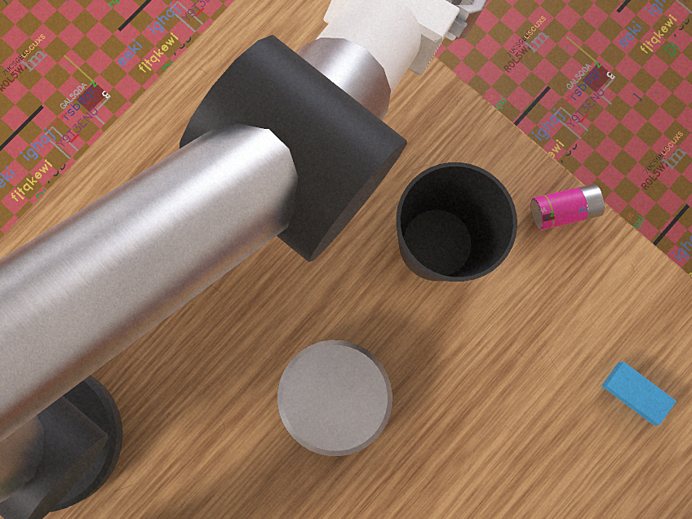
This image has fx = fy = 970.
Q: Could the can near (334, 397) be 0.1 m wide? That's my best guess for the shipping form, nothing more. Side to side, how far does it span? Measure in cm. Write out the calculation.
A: Distance: about 71.1 cm
Edges: (277, 398), (392, 398)
Span in the image = 392 - 277 = 115 px
Actual span = distance * span in the image / focal length = 71.1 * 115 / 970 = 8.4 cm
